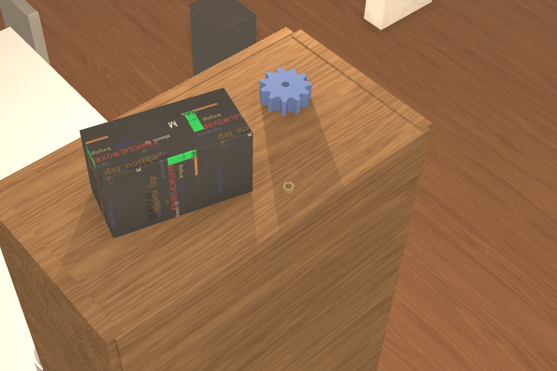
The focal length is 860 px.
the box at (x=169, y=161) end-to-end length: 0.15 m
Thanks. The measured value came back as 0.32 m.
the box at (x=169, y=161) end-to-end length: 0.32 m
